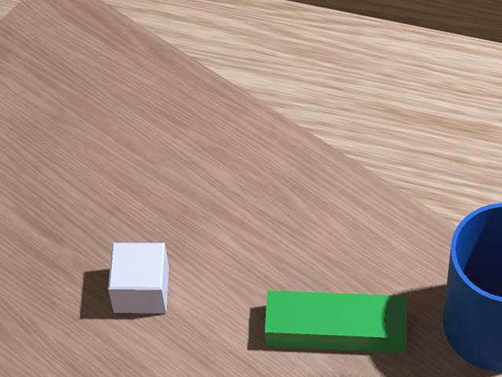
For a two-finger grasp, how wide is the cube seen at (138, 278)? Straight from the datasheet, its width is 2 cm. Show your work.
Actual span ≈ 2.0 cm (as stated)
Answer: 2.0 cm
